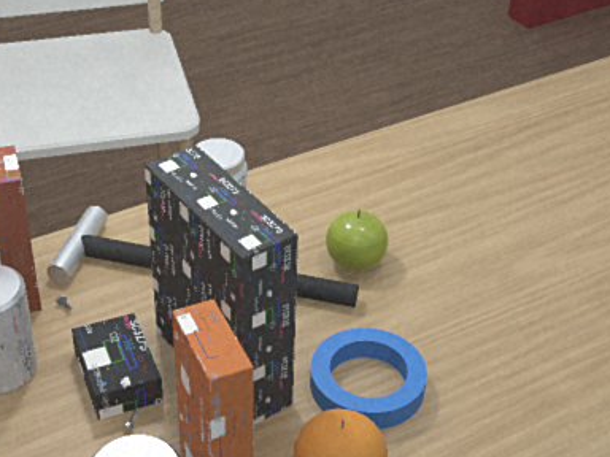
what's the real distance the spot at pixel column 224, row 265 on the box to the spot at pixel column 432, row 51 94.4 in
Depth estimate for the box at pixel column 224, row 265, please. 35.9 in
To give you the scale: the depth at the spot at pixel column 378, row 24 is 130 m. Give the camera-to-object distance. It looks closer to 131 in, so I'd double-check that 130 m.
